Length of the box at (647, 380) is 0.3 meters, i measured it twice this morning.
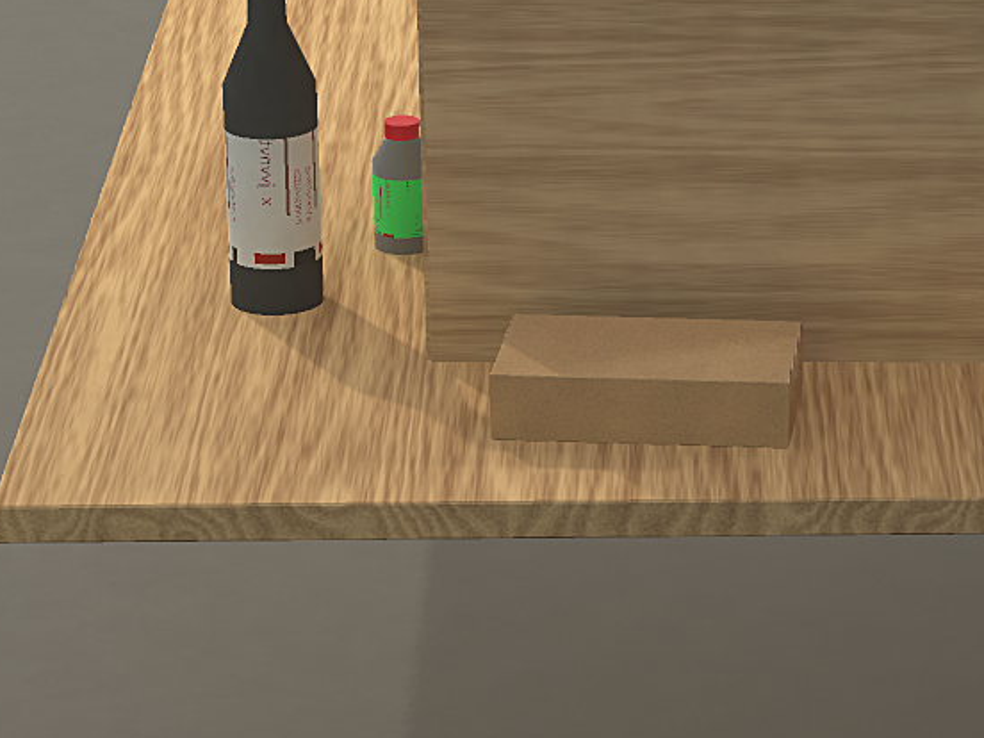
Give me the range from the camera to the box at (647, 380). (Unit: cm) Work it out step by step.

True size = 30.0 cm (your figure)
Edges: (490, 376), (801, 385)
Size in the image = √((801 − 490)² + (385 − 376)²) = 311 px
Focal length ≈ 4960 px
Depth = focal length × true size / size in the image = 4960 × 30.0 / 311 = 478.5 cm
